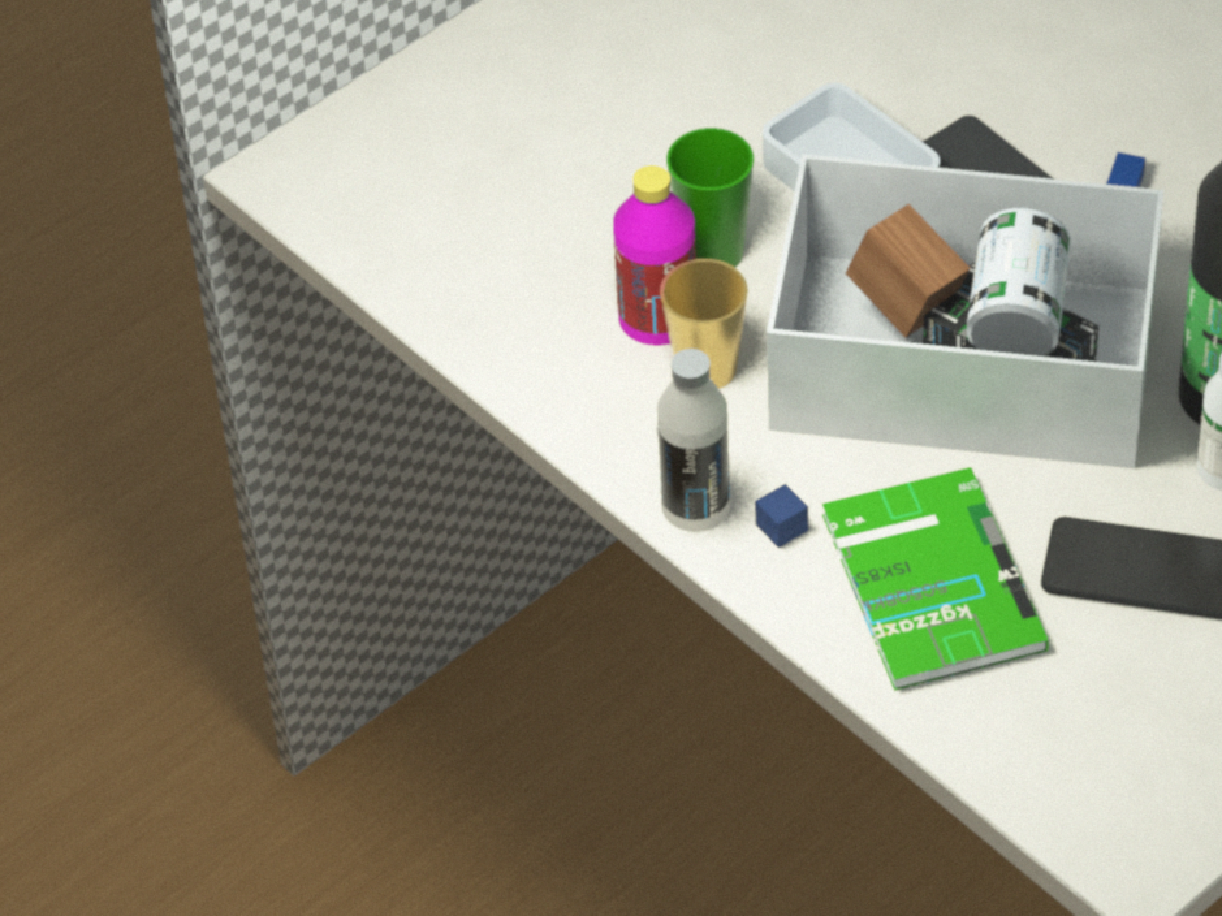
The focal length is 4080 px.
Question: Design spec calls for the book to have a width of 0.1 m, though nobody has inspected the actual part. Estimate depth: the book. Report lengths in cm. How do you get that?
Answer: True size: about 12.9 cm
Edge pixels: (861, 607), (1006, 548)
Size in the image = sqrt((1006 - 861)^2 + (607 - 548)^2) = 157 px
Depth = focal length * true size / size in the image = 4080 * 12.9 / 157 = 335.2 cm
